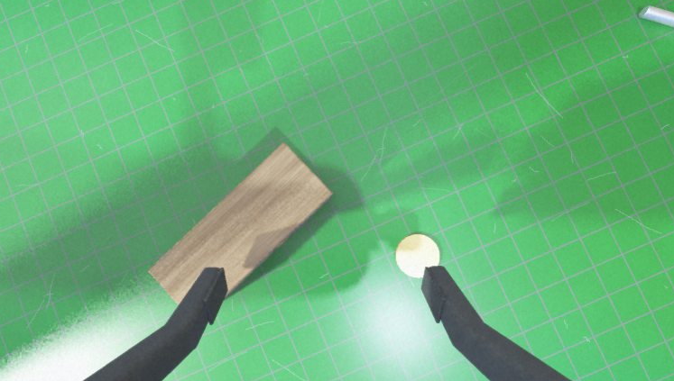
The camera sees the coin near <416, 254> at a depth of 16.1 cm.
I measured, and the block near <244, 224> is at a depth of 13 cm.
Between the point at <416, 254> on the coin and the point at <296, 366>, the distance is 9.5 cm.
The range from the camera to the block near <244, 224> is 13 cm.
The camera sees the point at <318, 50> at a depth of 16.8 cm.
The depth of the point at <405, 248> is 15.9 cm.
